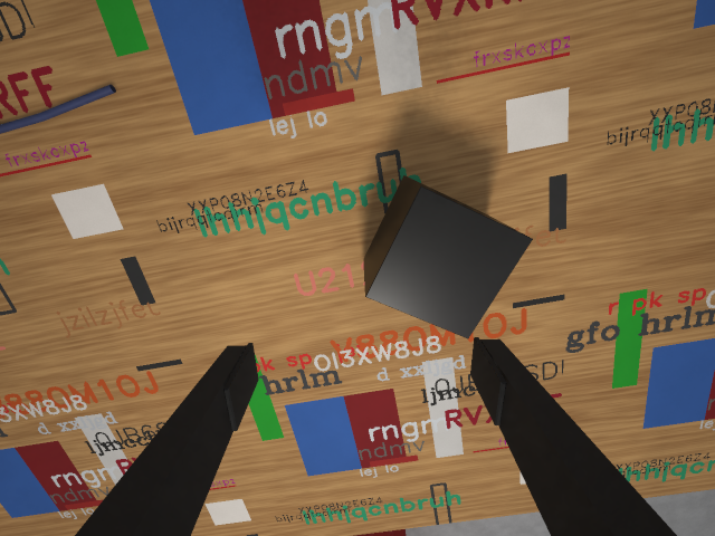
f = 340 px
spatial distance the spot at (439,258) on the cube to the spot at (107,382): 253mm
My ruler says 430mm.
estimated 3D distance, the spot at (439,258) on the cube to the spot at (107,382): 430mm
